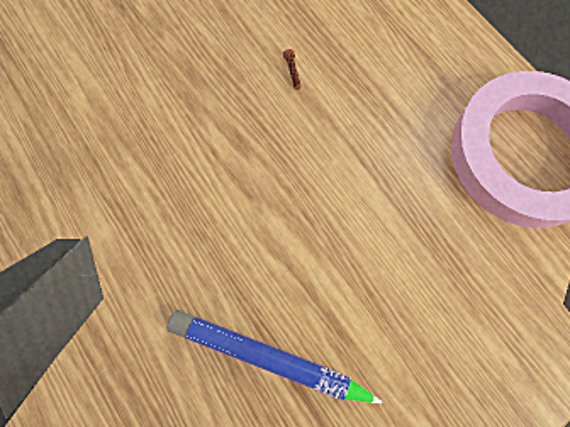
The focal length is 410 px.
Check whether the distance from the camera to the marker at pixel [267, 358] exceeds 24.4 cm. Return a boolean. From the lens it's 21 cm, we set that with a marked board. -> false
